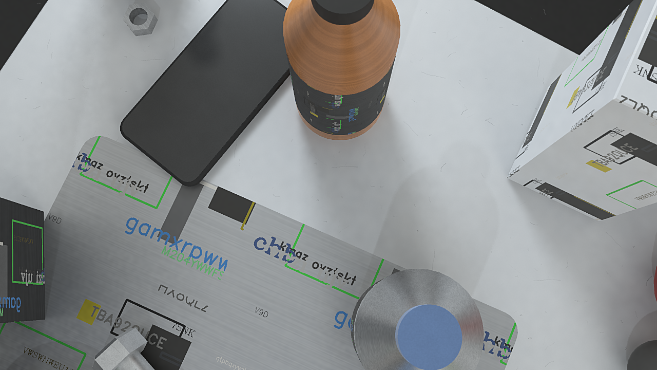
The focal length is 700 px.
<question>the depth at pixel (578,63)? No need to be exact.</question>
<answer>42 centimetres.</answer>
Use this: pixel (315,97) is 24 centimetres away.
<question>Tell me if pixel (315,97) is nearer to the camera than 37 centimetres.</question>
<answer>Yes.</answer>
